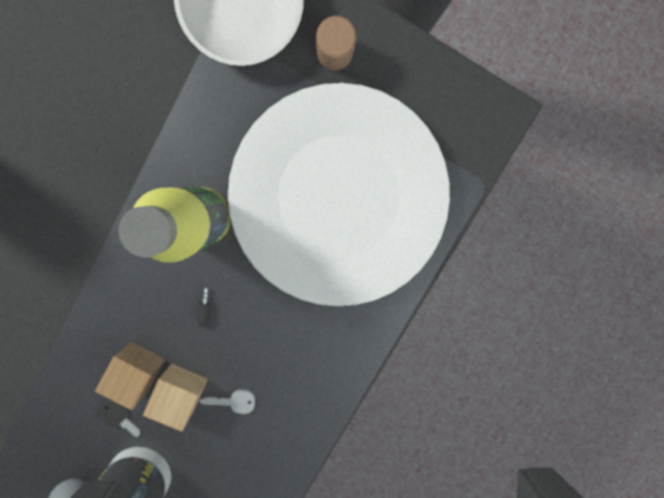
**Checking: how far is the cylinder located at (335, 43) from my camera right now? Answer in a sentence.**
The range from the camera to the cylinder located at (335, 43) is 350 mm.

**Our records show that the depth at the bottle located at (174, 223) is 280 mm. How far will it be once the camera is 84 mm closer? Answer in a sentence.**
That comes to 196 mm.

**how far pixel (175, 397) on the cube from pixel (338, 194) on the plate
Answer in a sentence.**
As the crow flies, pixel (175, 397) on the cube to pixel (338, 194) on the plate is 217 mm.

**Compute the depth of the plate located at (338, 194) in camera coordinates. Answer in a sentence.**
The distance between the lens and the plate located at (338, 194) is 399 mm.

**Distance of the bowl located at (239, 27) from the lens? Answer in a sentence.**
Along the camera's viewing axis, the bowl located at (239, 27) is 378 mm out.

